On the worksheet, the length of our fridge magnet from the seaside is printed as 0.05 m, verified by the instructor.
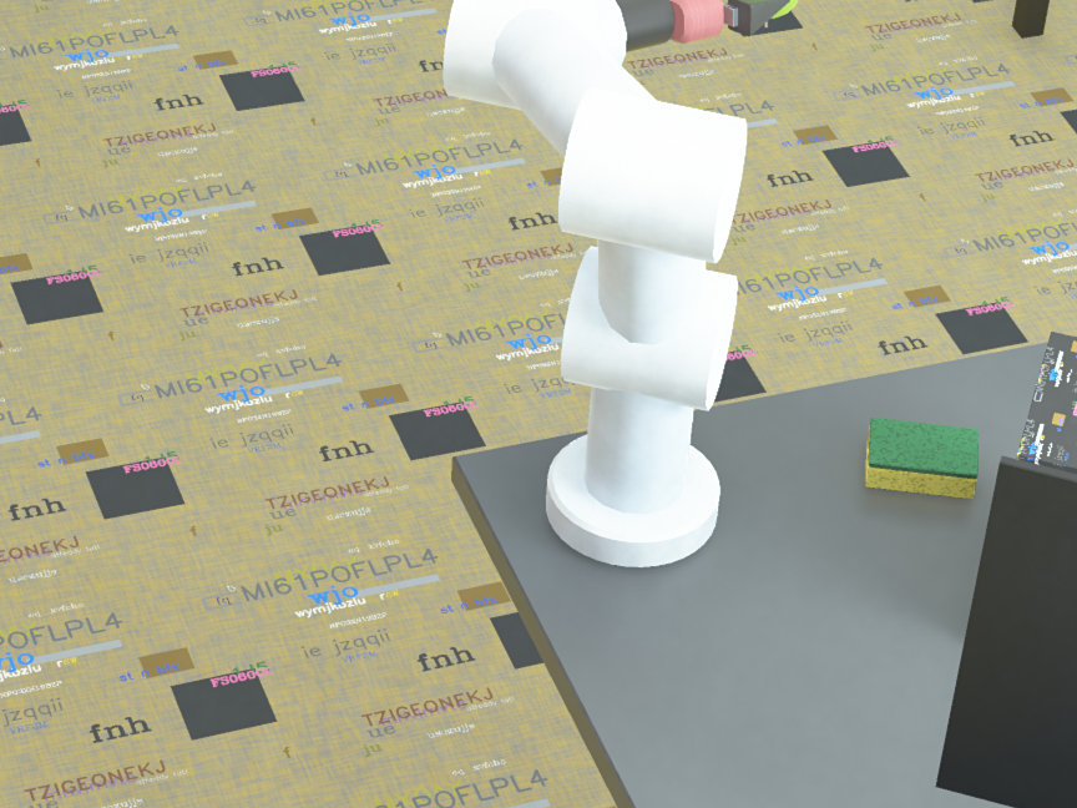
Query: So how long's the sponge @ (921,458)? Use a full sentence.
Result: The overall length of the sponge @ (921,458) works out to 0.09 m.
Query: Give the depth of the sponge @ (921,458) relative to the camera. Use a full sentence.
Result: The distance between the lens and the sponge @ (921,458) is 2.78 m.
